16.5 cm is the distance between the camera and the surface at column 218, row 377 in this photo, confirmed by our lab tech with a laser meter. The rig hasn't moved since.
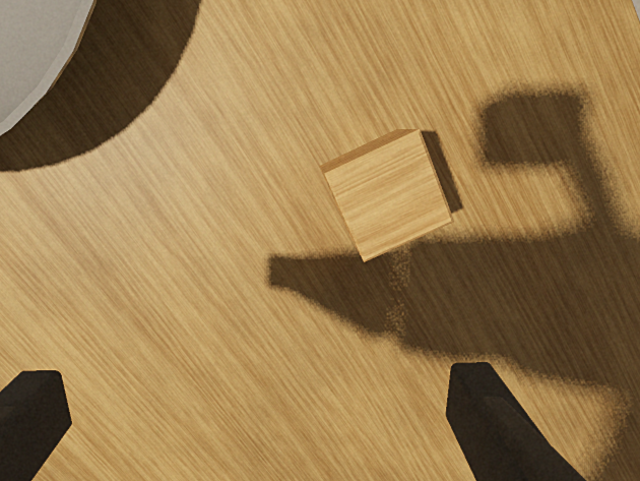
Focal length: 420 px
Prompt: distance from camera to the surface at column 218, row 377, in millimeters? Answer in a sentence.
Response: It's 165 millimeters.

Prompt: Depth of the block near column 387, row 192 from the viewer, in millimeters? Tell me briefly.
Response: 121 millimeters.

